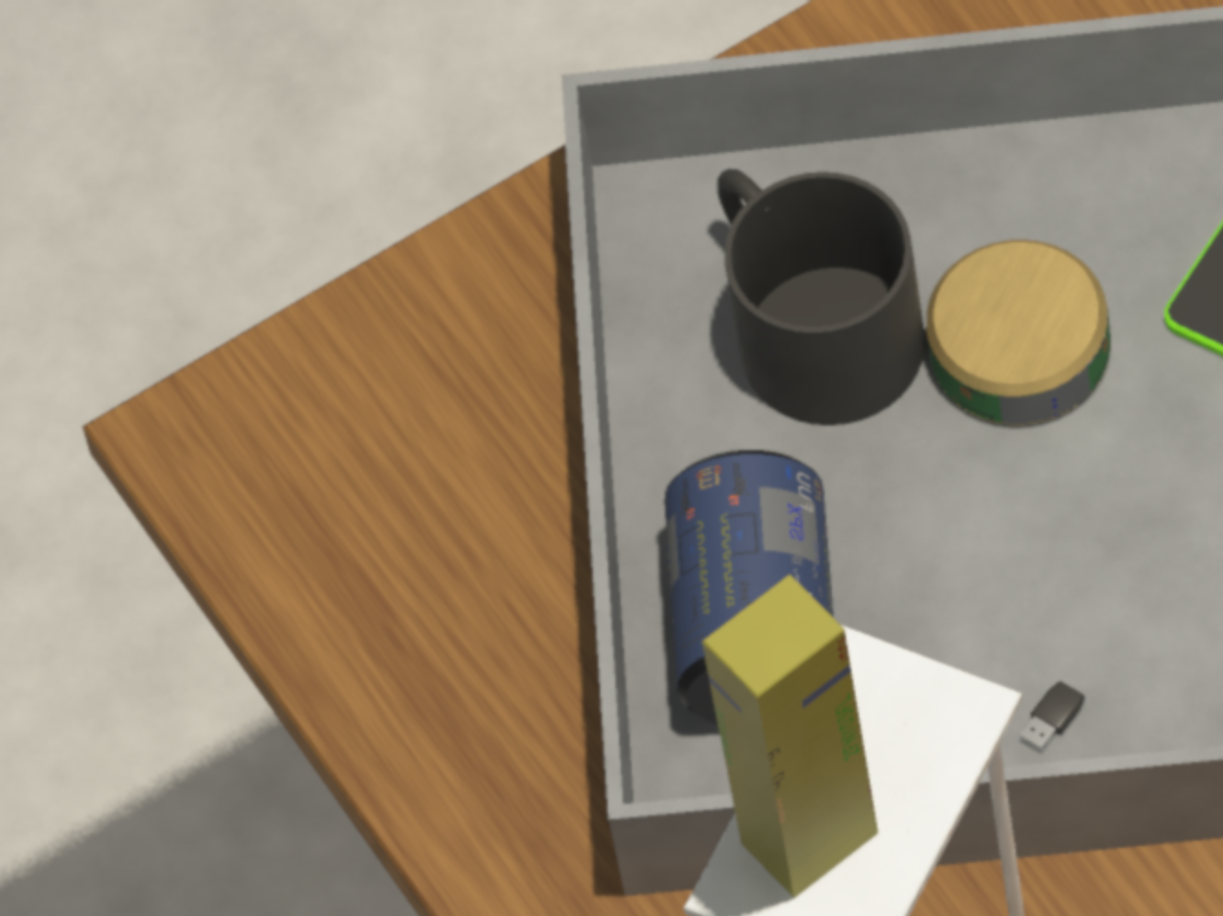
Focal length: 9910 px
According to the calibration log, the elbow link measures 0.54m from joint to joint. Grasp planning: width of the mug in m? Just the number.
0.09

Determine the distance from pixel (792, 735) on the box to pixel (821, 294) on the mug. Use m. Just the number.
0.61

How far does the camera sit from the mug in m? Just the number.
4.67

